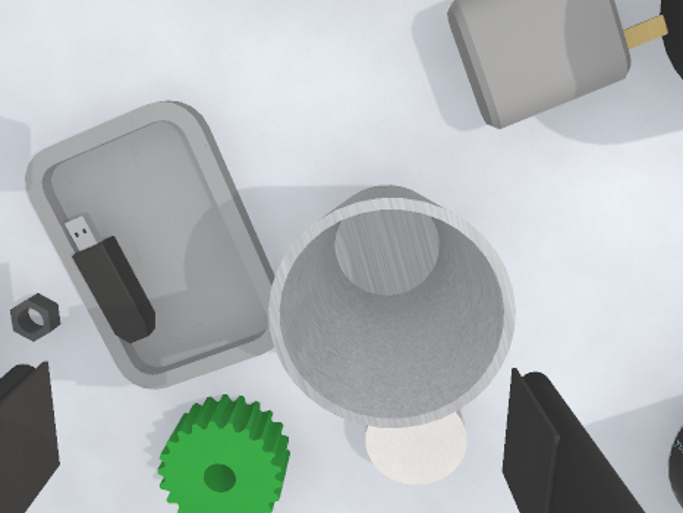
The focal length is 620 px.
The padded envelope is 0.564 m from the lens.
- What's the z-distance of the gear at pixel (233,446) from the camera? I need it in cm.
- about 24.6 centimetres
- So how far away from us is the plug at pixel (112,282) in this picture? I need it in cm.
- about 23.6 centimetres
